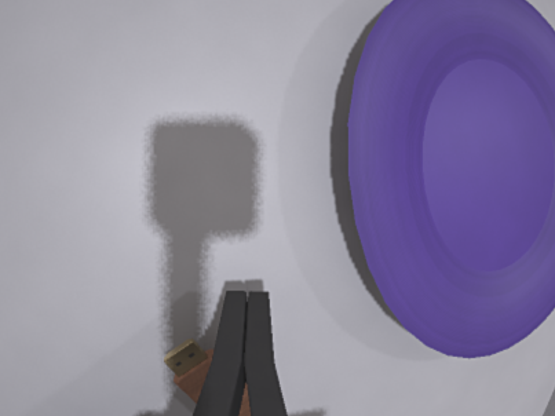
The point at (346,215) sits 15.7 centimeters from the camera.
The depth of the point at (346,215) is 15.7 centimeters.
